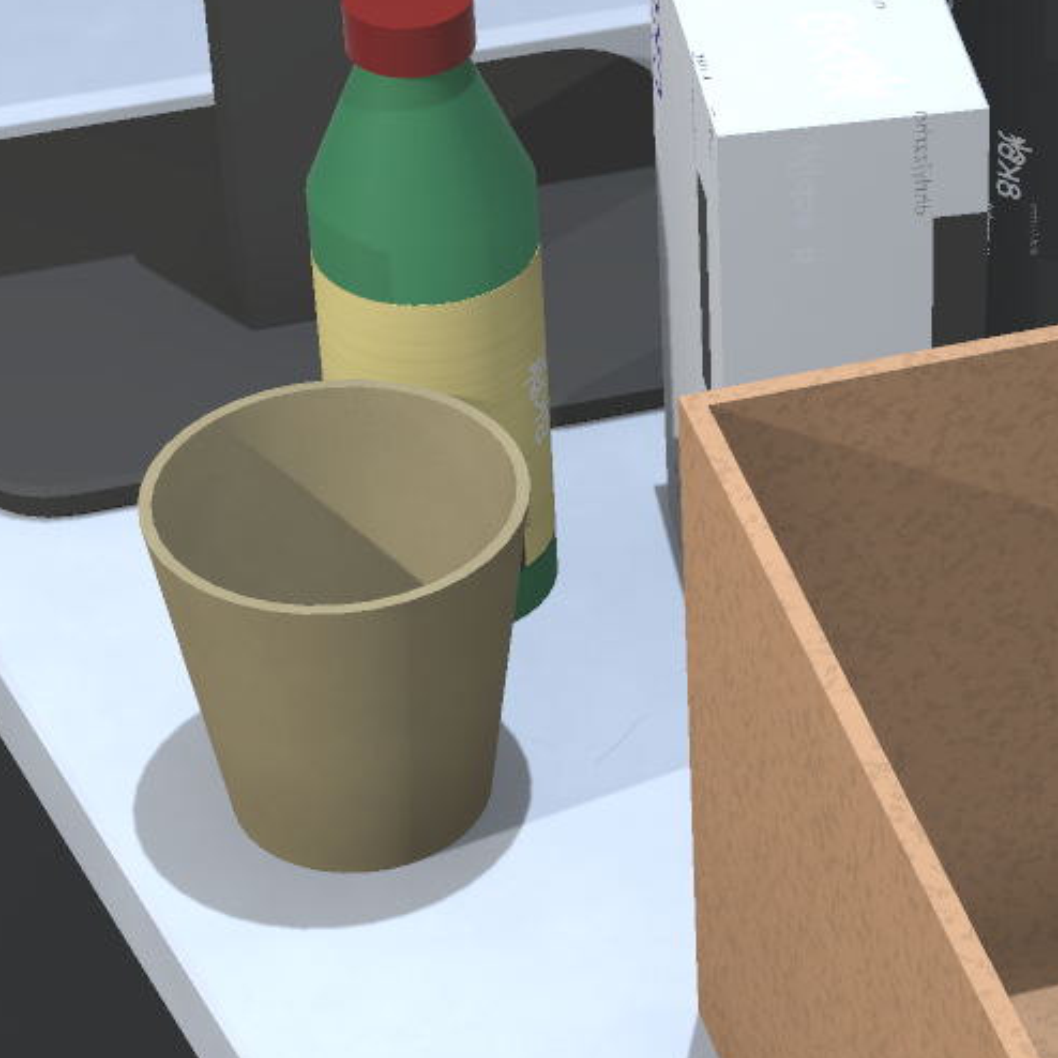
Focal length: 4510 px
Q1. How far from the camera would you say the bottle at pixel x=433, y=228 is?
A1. approx. 41 inches

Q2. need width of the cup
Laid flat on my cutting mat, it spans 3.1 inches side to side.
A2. 3.1 inches

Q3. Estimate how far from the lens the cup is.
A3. approx. 39.4 inches

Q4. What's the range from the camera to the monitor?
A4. approx. 48.8 inches

